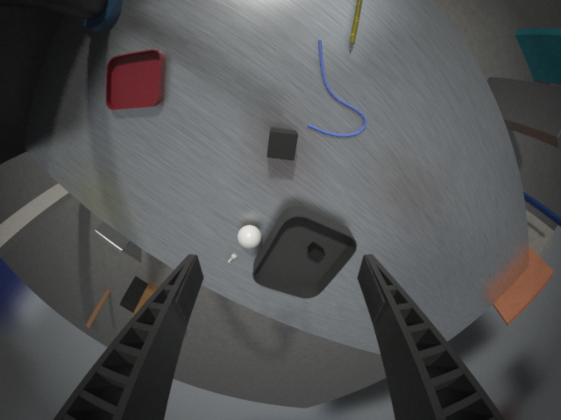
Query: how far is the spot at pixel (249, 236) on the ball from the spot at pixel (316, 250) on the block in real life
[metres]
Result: about 0.129 m
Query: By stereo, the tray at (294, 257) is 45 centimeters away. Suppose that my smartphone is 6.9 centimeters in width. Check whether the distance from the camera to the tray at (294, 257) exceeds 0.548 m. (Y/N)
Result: N
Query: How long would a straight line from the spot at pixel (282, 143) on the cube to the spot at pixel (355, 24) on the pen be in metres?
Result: about 0.226 m
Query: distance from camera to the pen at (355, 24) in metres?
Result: about 0.246 m
